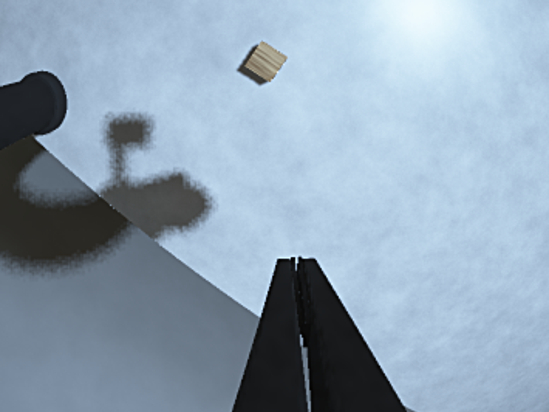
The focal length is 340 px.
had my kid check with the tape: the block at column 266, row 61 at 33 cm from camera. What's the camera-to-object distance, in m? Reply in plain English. It's 0.33 metres away.
